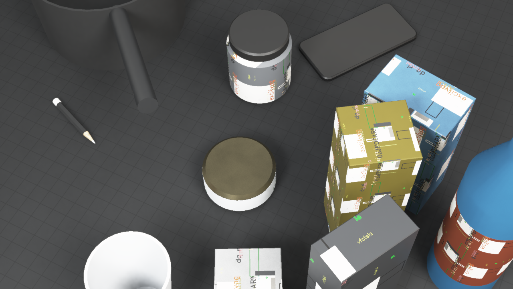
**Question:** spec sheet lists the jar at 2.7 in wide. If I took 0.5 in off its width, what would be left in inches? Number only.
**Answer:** 2.2

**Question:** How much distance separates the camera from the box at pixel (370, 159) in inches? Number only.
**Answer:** 22.6

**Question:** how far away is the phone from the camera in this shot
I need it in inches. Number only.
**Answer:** 33.7

